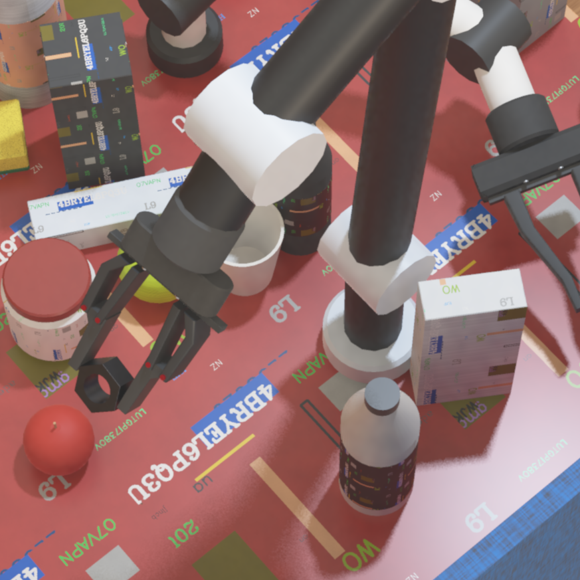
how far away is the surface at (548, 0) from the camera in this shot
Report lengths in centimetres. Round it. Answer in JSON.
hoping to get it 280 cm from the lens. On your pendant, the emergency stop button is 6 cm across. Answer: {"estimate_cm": 231}
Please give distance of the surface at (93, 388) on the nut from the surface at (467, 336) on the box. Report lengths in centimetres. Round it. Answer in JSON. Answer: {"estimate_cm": 38}
